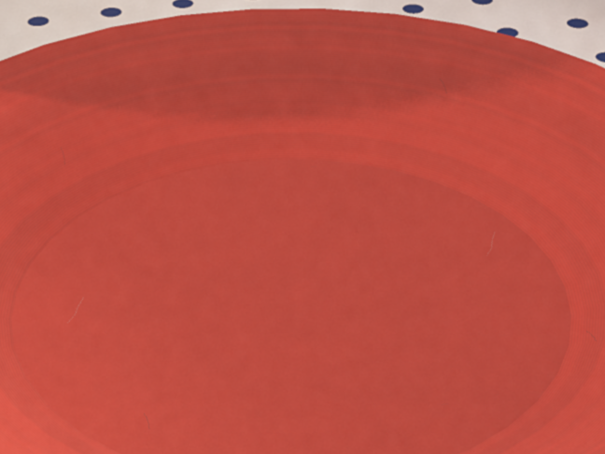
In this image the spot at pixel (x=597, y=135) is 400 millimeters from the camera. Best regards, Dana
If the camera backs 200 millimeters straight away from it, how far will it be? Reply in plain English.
That would be 600 millimeters.
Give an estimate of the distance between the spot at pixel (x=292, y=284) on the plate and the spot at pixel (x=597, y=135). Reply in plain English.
Taking depth into account, the spot at pixel (x=292, y=284) on the plate and the spot at pixel (x=597, y=135) are 74 millimeters apart.
